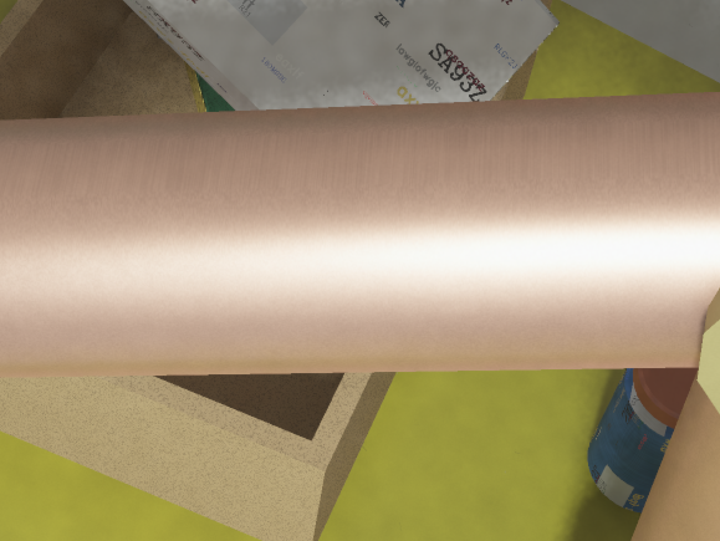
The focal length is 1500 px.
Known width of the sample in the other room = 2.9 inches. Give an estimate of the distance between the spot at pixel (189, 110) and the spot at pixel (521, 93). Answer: 9.3 inches
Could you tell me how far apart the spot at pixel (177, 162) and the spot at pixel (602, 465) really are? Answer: 21.6 inches
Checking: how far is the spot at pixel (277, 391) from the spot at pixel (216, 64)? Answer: 8.4 inches
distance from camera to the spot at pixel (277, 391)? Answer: 37.2 inches
